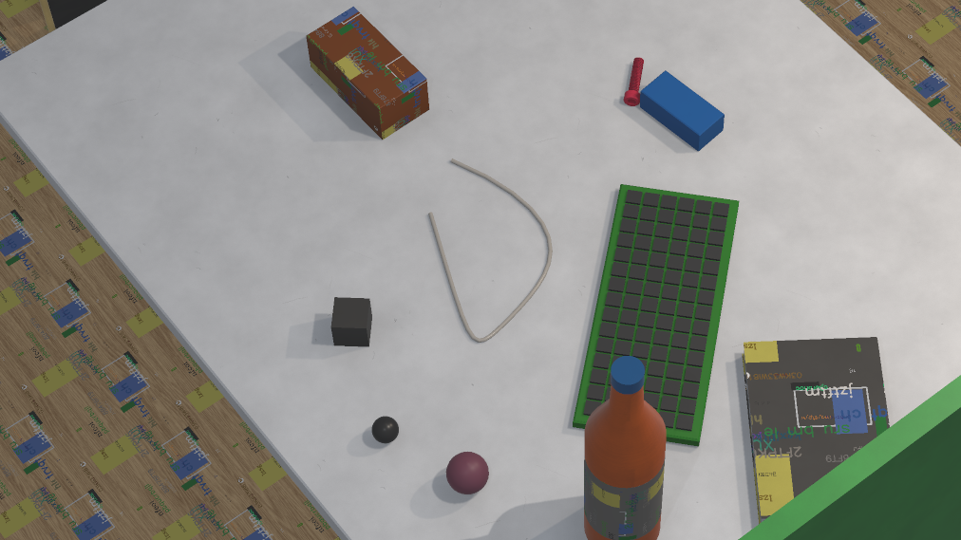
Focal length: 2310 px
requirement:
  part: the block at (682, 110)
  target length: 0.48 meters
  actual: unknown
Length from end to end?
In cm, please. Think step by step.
Depth ~ 254.5 cm
Edges: (647, 84), (715, 135)
Span in pixels = sqrt((715 - 647)**2 + (135 - 84)**2) = 85 px
Actual span = depth * span in pixels / focal length = 254.5 * 85 / 2310 = 9.4 cm
